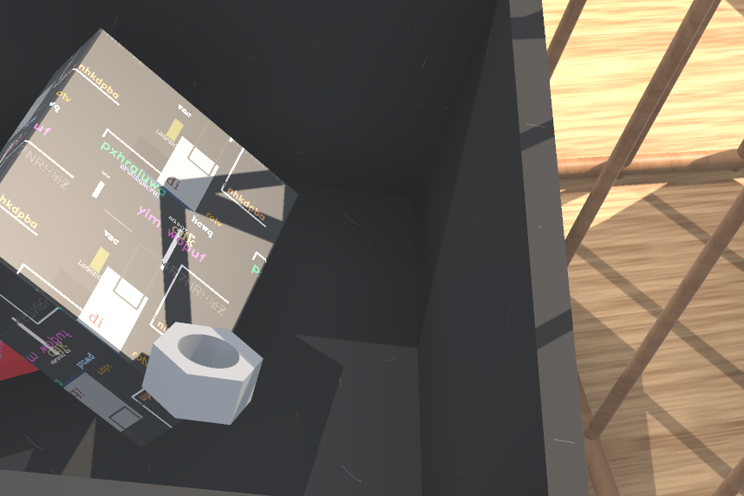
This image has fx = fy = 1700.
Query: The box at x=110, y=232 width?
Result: 82 millimeters
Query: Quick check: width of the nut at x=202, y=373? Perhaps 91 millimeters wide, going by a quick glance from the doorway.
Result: 28 millimeters
